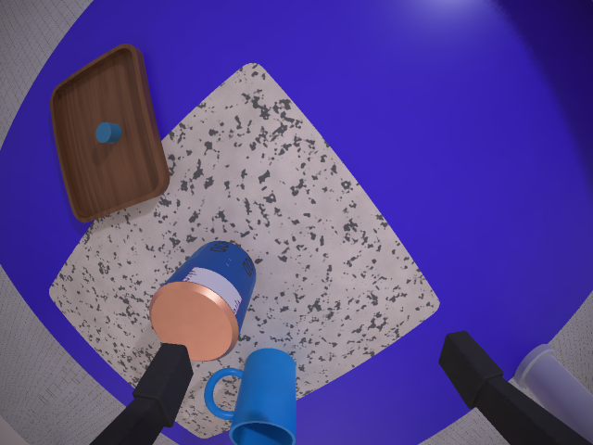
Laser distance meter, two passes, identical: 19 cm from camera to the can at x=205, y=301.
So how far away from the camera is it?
The depth is 19 cm.
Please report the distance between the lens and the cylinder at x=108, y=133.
The depth is 24.5 cm.
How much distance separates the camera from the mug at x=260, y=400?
24.1 cm from the camera.
